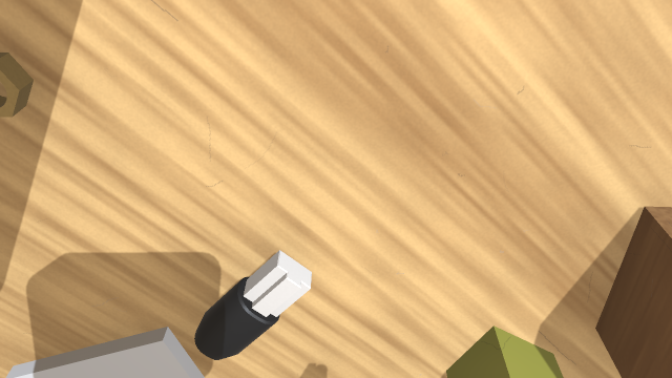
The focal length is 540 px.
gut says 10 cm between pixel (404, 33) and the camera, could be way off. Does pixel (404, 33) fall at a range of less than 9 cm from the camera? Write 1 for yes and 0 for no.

0

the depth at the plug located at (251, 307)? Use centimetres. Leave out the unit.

15

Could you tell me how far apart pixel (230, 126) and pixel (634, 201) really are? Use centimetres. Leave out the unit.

11

